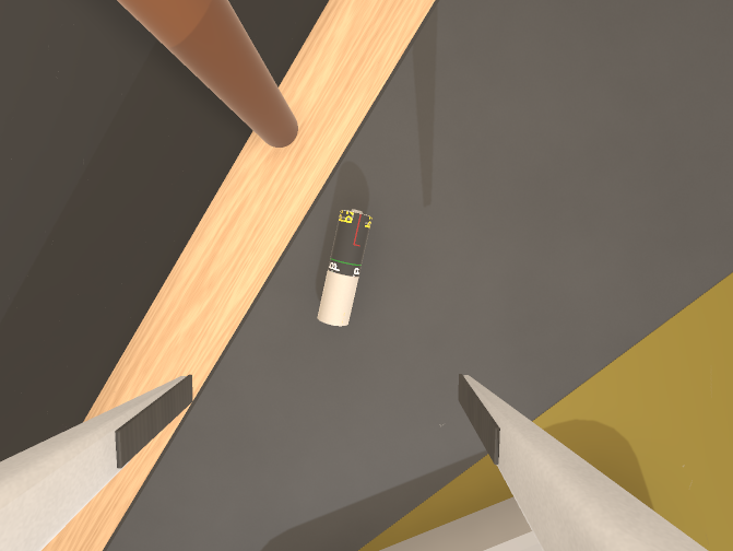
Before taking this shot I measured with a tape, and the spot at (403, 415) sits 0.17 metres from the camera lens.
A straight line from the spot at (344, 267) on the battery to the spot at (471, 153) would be 0.08 metres long.
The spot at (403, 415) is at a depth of 0.17 metres.
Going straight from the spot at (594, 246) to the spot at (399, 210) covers 0.1 metres.
